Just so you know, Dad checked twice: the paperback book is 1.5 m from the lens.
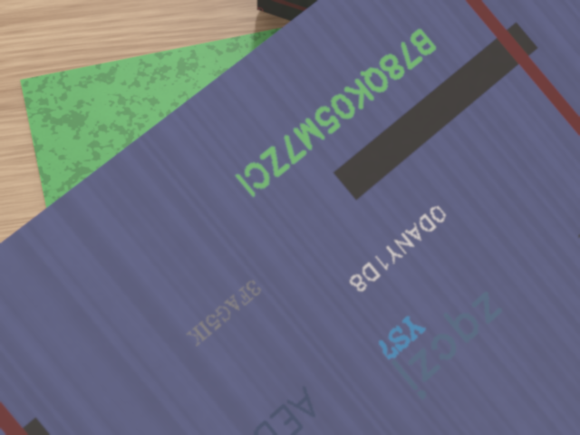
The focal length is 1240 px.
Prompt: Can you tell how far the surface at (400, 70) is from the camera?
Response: 0.184 m

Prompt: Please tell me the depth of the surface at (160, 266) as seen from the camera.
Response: 0.17 m

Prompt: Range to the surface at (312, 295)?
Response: 0.174 m

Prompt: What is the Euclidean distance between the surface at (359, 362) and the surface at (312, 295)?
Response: 0.011 m

